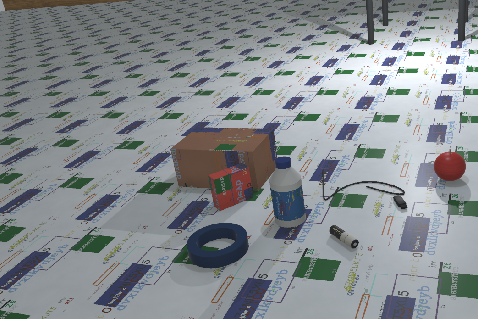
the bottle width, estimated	60 mm.
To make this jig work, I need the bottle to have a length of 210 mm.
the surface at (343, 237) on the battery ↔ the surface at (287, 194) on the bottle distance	135 mm.
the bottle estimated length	140 mm.
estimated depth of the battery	952 mm.
